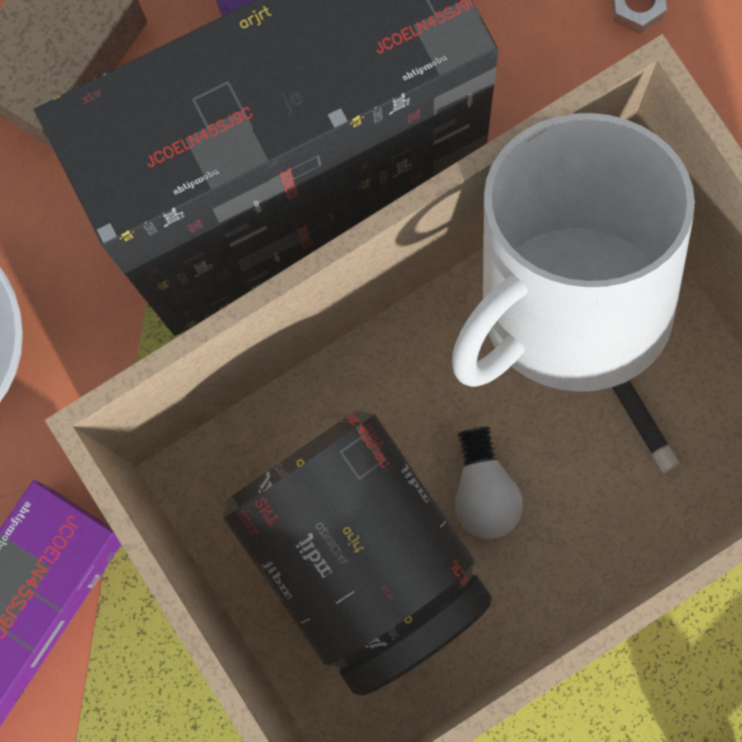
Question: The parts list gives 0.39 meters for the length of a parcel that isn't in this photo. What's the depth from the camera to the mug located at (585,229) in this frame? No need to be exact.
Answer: The camera is 0.85 meters from the mug located at (585,229).

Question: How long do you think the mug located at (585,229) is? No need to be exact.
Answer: My estimate is 0.12 meters.

